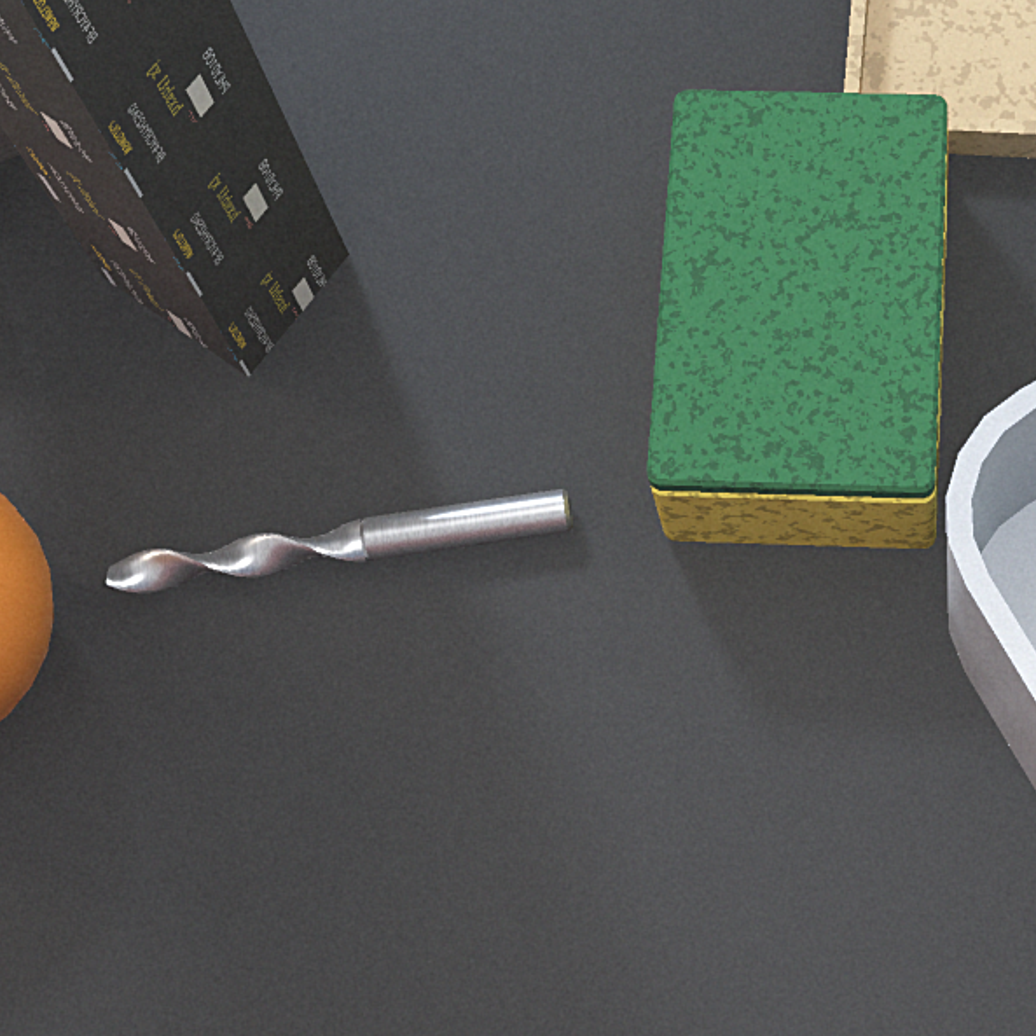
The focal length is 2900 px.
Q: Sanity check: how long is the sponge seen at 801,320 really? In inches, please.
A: 4
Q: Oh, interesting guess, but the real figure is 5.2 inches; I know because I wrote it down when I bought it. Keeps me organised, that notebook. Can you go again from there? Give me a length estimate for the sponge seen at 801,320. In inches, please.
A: 5.2
